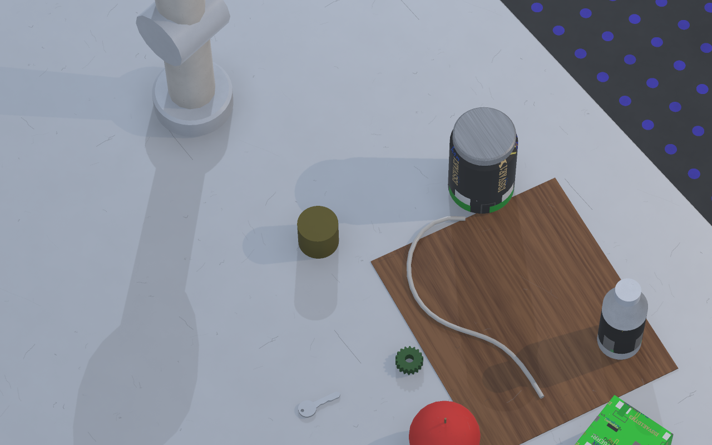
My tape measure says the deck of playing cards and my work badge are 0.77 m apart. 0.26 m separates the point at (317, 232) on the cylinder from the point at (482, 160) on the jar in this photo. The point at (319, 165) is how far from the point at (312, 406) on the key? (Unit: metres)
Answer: Straight line: 0.39 m.
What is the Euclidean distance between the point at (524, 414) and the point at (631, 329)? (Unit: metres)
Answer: 0.19 m
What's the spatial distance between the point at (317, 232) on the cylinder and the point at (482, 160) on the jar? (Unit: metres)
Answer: That's given as 0.26 m.
